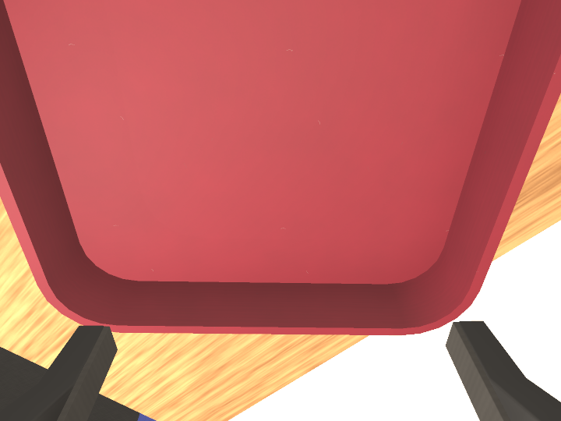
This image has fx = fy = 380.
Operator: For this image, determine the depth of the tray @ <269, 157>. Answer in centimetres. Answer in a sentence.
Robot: The tray @ <269, 157> sits 23.5 cm from the camera.
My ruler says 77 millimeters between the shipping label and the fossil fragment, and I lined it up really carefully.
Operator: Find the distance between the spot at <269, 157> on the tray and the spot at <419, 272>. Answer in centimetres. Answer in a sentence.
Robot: The segment joining the spot at <269, 157> on the tray and the spot at <419, 272> has a length of 14.6 cm.
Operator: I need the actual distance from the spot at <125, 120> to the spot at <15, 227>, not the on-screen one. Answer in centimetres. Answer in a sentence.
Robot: The straight-line distance between the spot at <125, 120> and the spot at <15, 227> is 8.4 cm.
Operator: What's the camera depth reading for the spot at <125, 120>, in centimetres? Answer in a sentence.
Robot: Along the camera's viewing axis, the spot at <125, 120> is 22.2 cm out.
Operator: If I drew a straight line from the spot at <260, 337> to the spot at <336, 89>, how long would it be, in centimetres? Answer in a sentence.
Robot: Measured in 3D, the distance from the spot at <260, 337> to the spot at <336, 89> is 21.5 cm.
